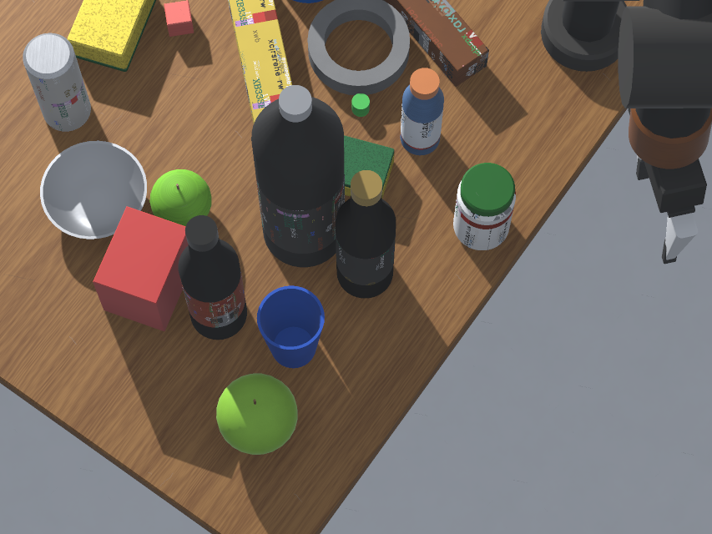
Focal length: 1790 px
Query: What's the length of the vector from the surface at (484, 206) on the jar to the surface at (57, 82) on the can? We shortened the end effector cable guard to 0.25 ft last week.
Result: 1.5 ft.
